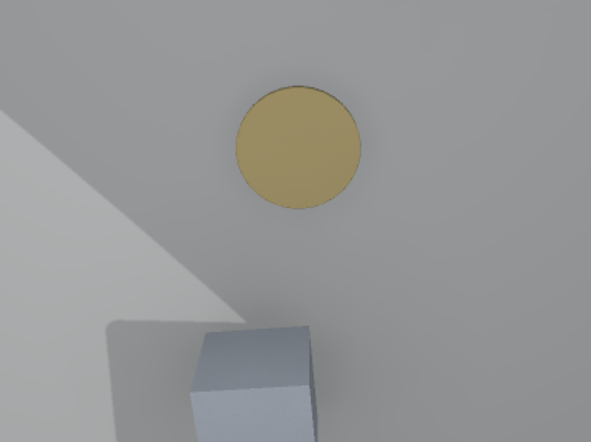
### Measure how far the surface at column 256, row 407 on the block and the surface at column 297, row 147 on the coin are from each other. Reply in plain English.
That's roughly 5.3 centimeters.

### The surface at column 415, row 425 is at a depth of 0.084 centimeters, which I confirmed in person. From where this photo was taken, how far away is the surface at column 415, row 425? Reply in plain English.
About 17.1 centimeters, going by the photo. Is 0.084 centimeters a typo?

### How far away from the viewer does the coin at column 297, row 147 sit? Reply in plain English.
Looks like 14.5 centimeters.

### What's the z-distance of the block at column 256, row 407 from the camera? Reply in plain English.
That's 14.2 centimeters.

